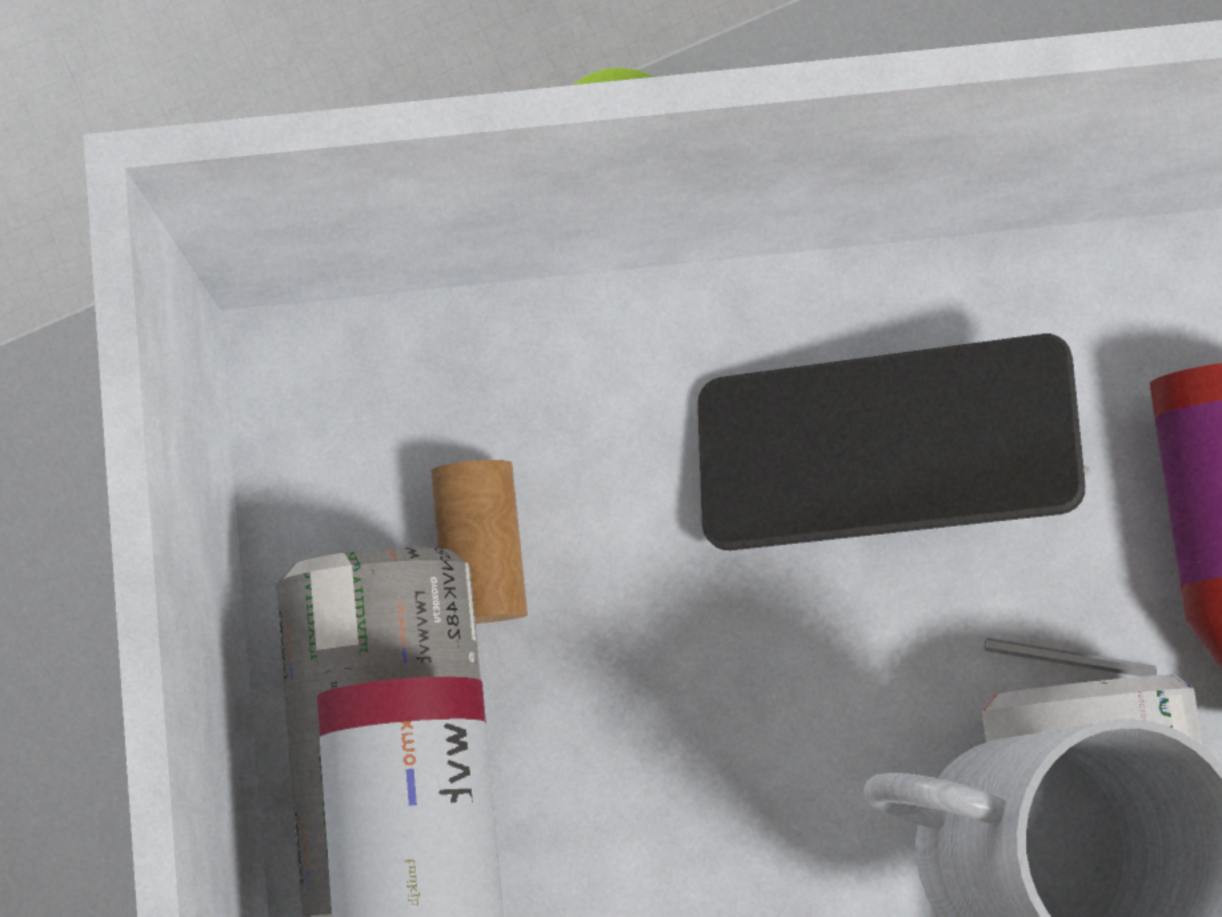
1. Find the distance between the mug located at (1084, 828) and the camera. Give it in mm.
829 millimeters
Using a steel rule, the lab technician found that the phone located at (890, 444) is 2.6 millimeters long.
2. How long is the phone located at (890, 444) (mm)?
It looks closer to 154 millimeters, so I'd double-check that 2.6 millimeters.
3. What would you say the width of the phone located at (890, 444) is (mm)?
75 millimeters
